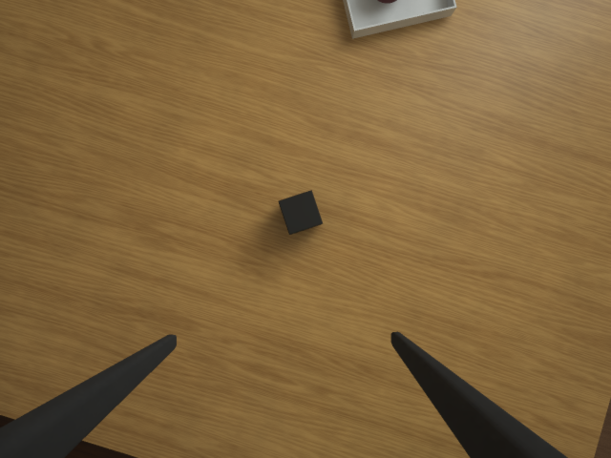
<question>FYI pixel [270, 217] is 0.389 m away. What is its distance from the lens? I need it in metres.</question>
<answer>It's 0.389 m, as stated.</answer>
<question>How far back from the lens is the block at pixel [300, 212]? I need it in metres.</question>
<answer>The camera is 0.347 m from the block at pixel [300, 212].</answer>
